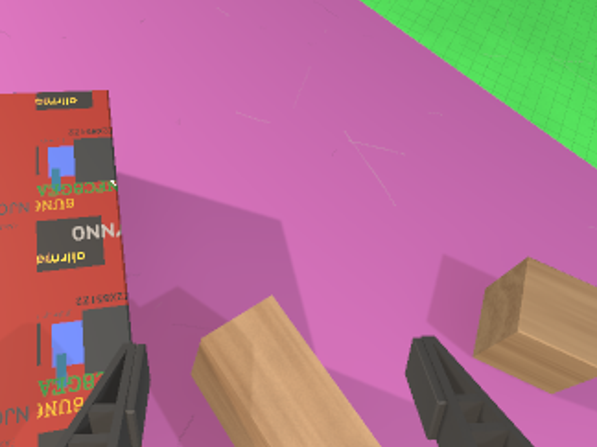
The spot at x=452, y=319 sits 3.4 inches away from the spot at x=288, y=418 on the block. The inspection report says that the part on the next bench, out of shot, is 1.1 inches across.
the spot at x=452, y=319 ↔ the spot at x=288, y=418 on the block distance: 3.4 inches
